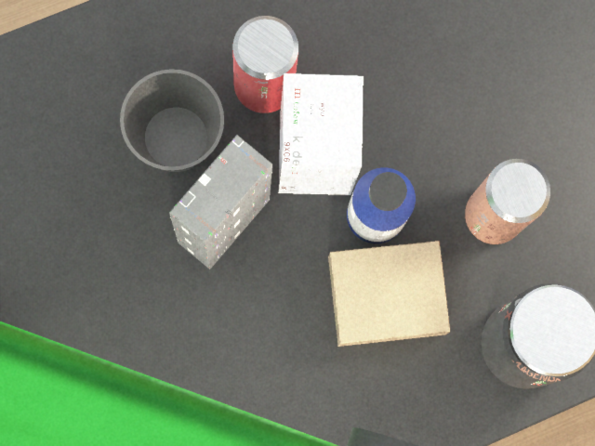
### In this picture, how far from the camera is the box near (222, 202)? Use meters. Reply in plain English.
The camera is separated from the box near (222, 202) by 1.24 m.

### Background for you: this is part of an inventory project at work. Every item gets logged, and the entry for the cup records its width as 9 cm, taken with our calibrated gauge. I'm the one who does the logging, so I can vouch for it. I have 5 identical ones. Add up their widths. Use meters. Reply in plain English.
Going by the figure you gave, it's 0.45 m.

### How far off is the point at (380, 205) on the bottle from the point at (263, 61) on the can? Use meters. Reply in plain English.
The point at (263, 61) on the can and the point at (380, 205) on the bottle are 0.15 m apart.

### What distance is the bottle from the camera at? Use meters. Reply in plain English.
Measured from the camera, the bottle is 1.29 m away.

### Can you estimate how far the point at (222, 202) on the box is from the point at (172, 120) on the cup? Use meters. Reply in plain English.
The point at (172, 120) on the cup and the point at (222, 202) on the box are 0.2 m apart.

